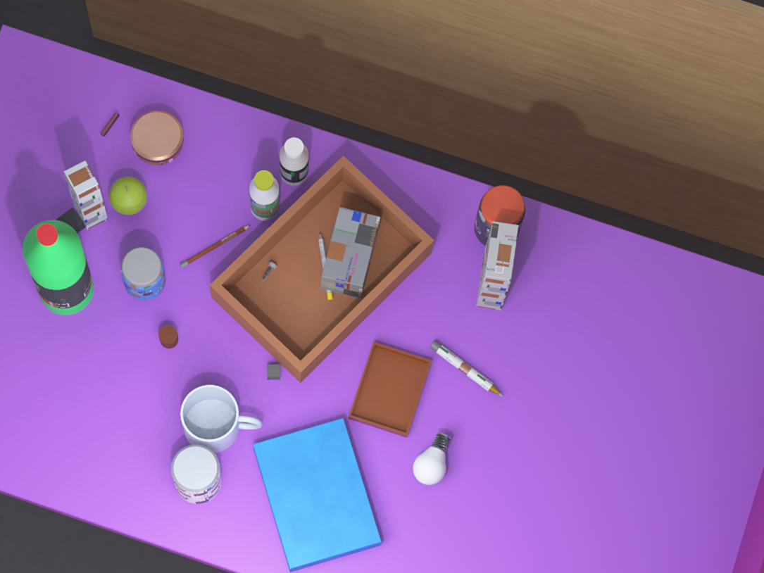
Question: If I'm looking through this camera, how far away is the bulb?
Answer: approx. 364 cm

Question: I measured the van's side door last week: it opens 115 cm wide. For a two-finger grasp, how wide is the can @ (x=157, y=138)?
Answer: approx. 9 cm

